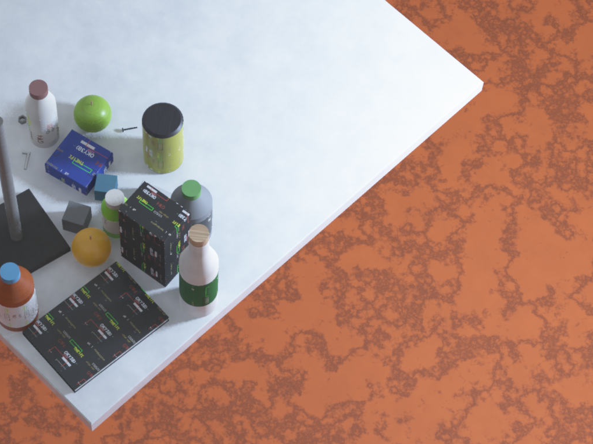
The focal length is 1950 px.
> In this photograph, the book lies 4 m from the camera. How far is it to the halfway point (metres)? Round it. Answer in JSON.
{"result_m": 2}
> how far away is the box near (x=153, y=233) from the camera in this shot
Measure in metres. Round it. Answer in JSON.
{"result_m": 3.9}
